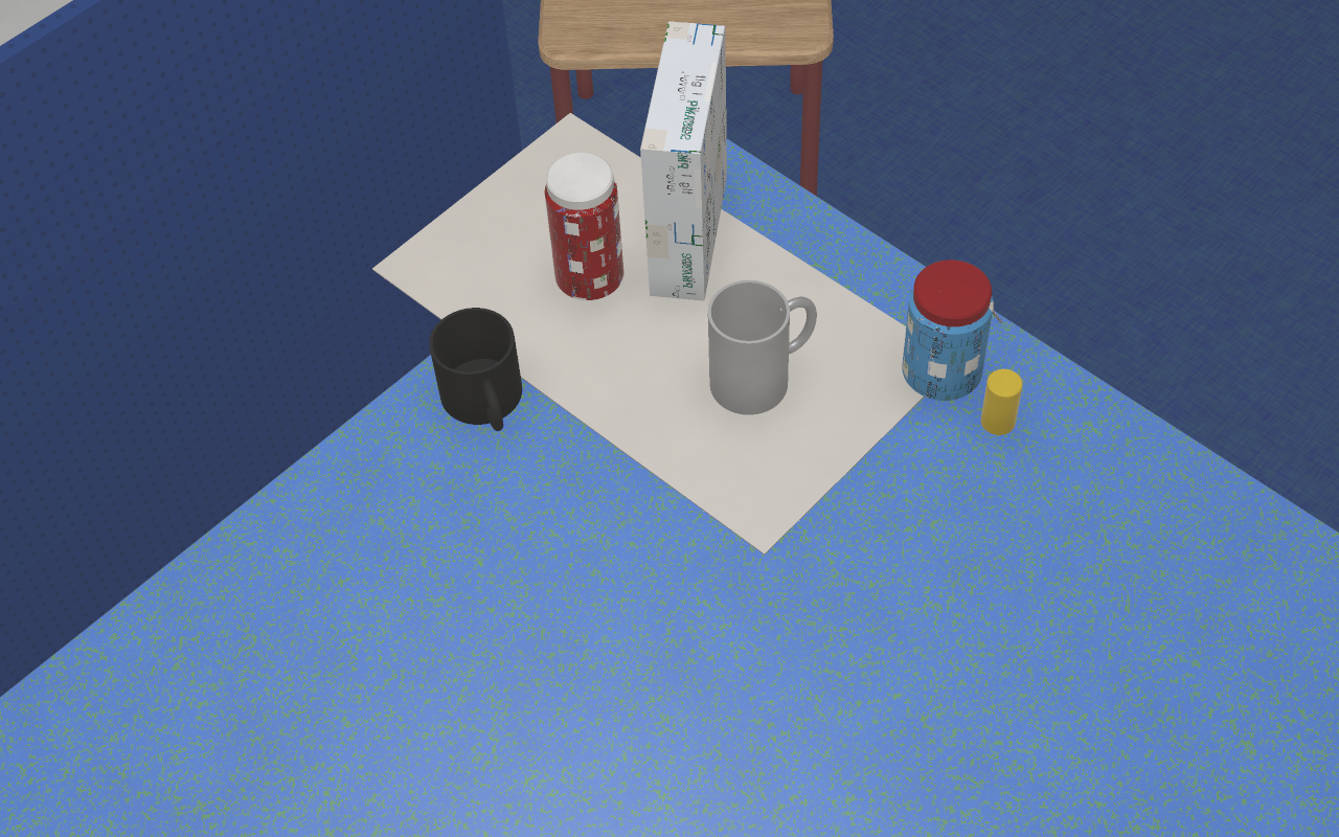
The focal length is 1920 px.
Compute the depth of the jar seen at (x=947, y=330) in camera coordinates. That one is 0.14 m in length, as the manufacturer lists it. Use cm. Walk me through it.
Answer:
Real size = 14.0 cm (from the question)
Edges: (937, 398), (957, 261)
Apparent size = √((957 - 937)² + (398 - 261)²) = 138 px
Distance from the camera = focal length · real size / apparent size = 1920 · 14.0 / 138 = 194.8 cm
